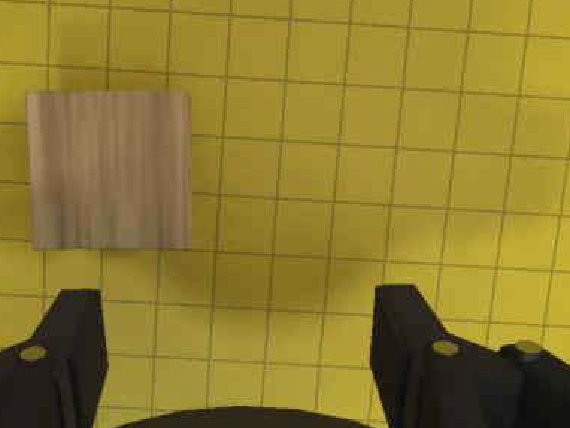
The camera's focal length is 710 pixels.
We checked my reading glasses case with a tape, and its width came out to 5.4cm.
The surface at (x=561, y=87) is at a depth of 21cm.
